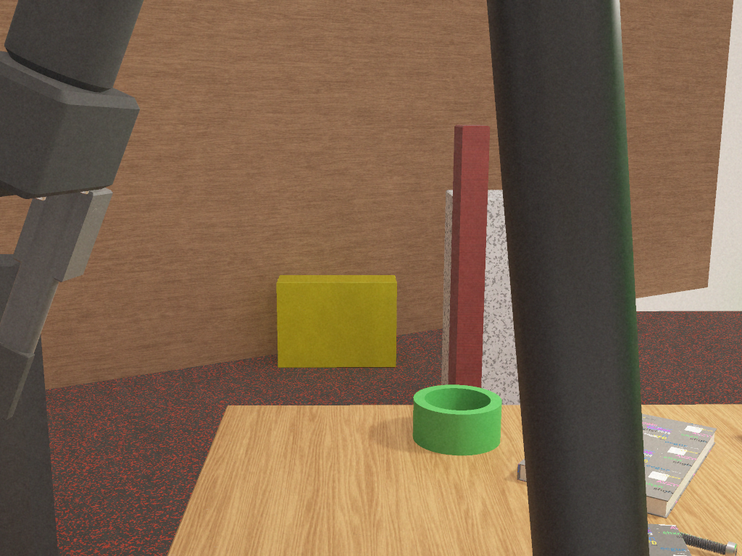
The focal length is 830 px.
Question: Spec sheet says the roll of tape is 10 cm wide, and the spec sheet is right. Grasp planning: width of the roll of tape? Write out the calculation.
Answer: Actual size ≈ 10.0 cm, as given
So the width is 10.0 cm.
